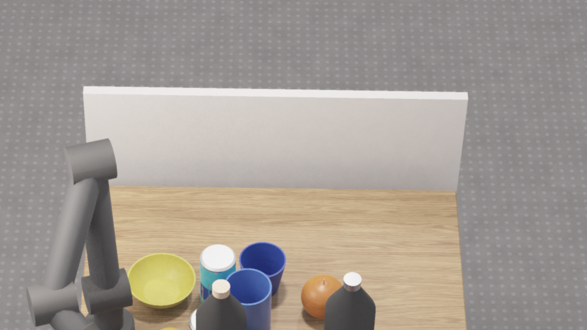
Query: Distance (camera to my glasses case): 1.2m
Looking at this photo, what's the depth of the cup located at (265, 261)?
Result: Estimated at 3.92m.
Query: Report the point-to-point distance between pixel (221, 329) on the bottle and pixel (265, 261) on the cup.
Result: About 0.4m apart.
